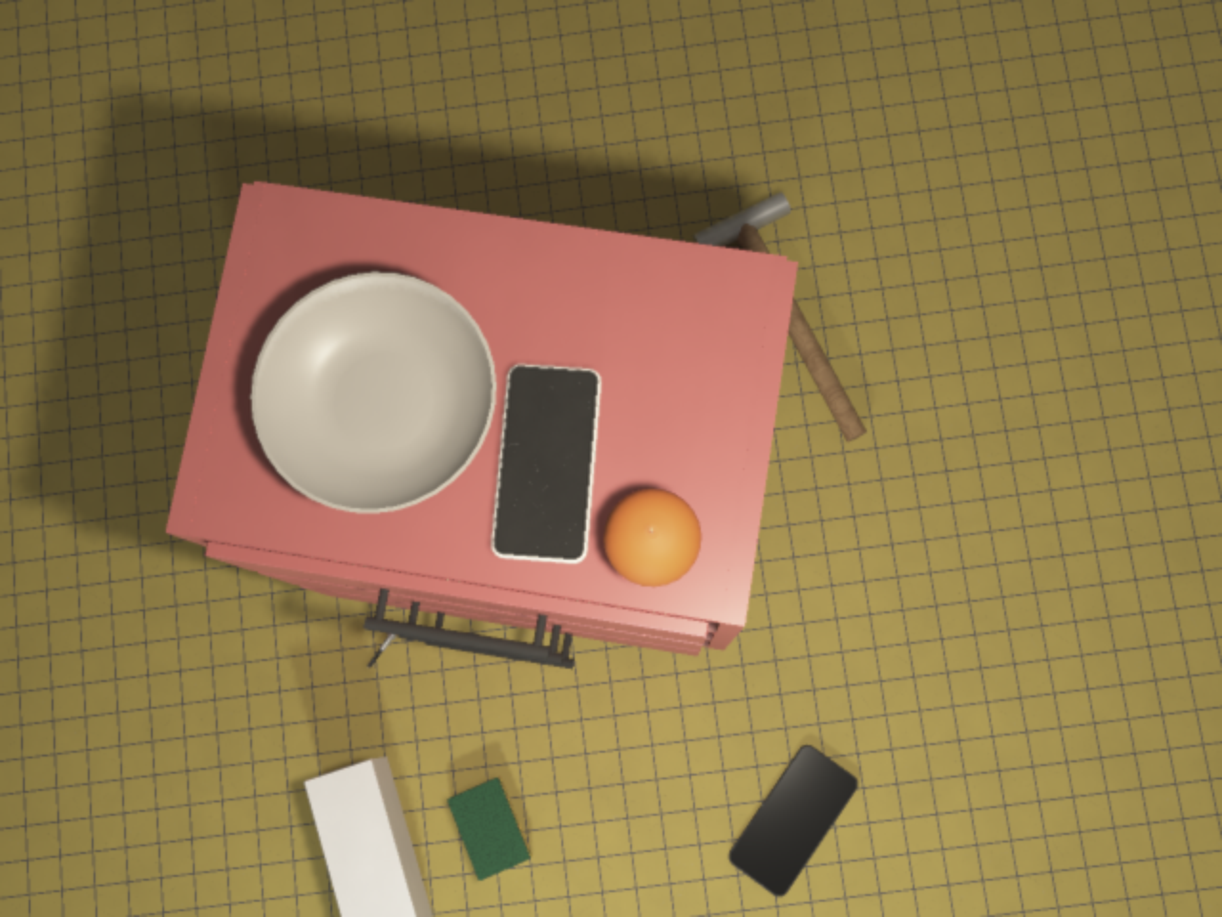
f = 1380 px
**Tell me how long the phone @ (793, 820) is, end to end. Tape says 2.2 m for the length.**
It looks closer to 0.15 m, so I'd double-check that 2.2 m.

